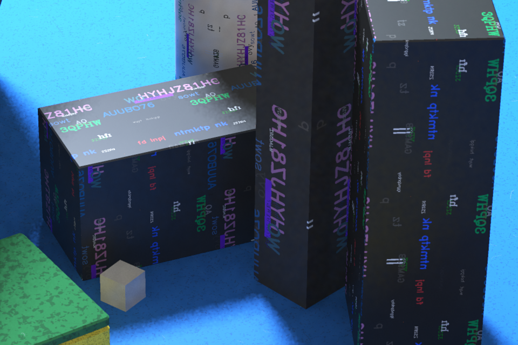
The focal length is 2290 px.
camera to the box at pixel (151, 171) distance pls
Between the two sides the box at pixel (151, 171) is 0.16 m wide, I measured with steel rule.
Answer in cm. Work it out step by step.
Actual size = 16.0 cm (given)
Edge pixels: (41, 198), (255, 154)
Size in pixels = √((255 - 41)² + (198 - 154)²) = 218 px
Depth = focal length × actual size / size in pixels = 2290 × 16.0 / 218 = 168.1 cm
